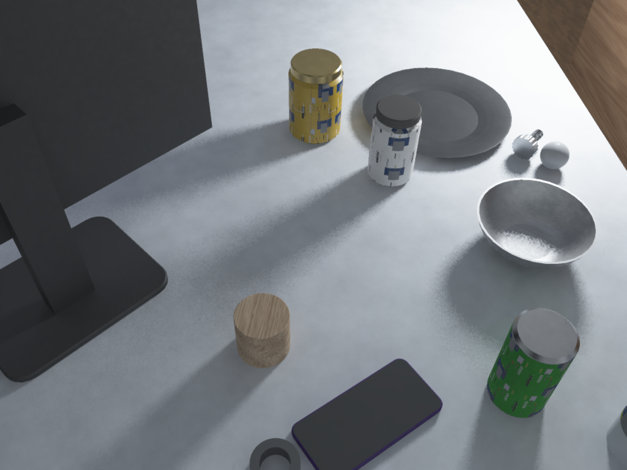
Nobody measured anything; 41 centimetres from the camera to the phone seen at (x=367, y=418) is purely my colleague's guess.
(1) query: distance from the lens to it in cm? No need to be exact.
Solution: ~68 centimetres
